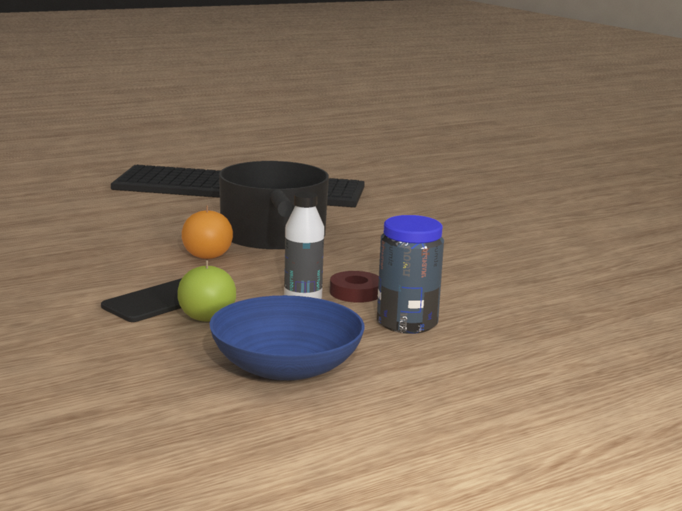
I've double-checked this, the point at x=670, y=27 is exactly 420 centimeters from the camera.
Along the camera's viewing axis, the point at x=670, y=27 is 420 centimeters out.
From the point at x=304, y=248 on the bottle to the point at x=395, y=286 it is 15 centimeters.
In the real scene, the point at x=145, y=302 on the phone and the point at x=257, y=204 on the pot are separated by 29 centimeters, point to point.
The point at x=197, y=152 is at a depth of 220 centimeters.
